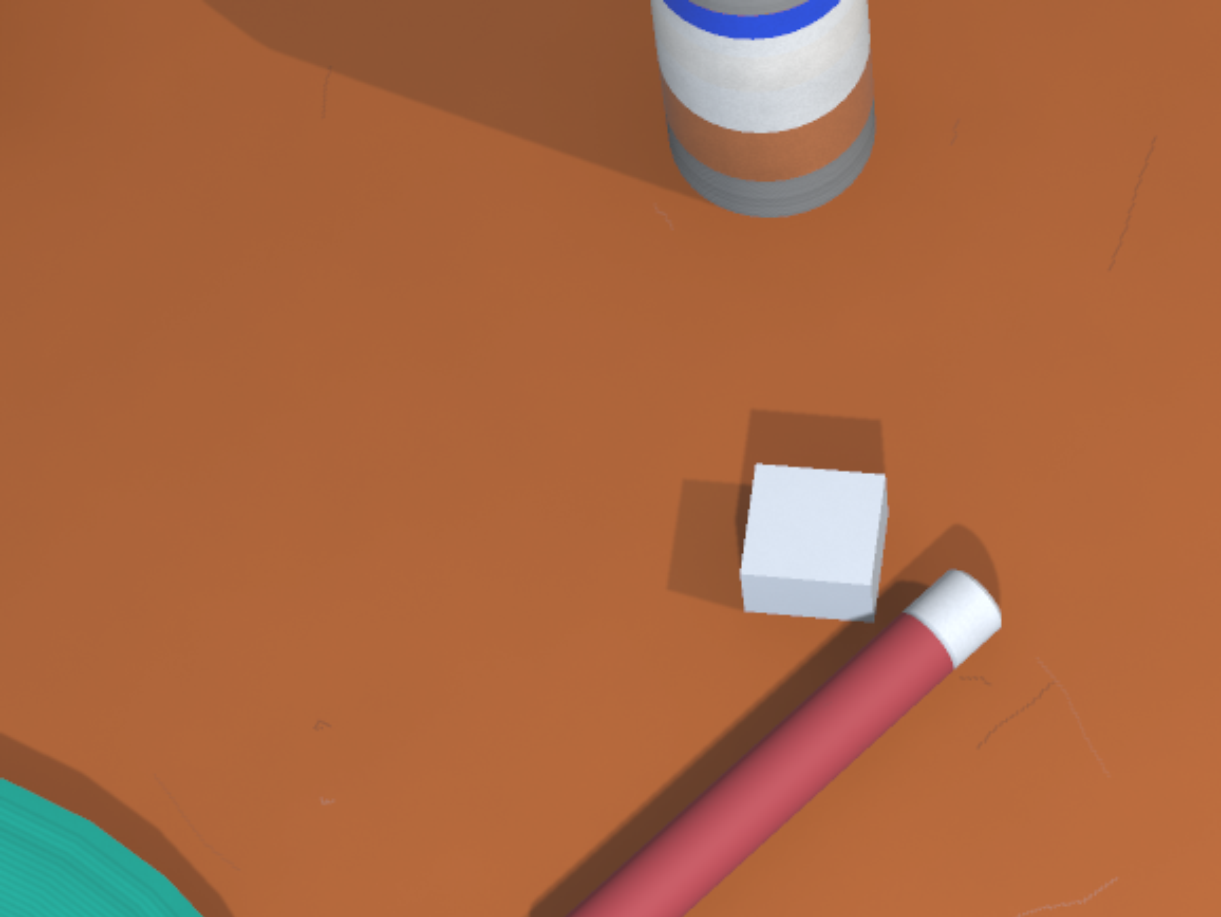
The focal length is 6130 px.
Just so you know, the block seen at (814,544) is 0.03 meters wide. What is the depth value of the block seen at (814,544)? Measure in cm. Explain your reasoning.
Physical size = 3.0 cm, as given
Endpoints: (745, 537), (882, 548)
Size in pixels = sqrt((882 - 745)^2 + (548 - 537)^2) = 137 px
Distance from the camera = focal length * physical size / size in pixels = 6130 * 3.0 / 137 = 134.2 cm
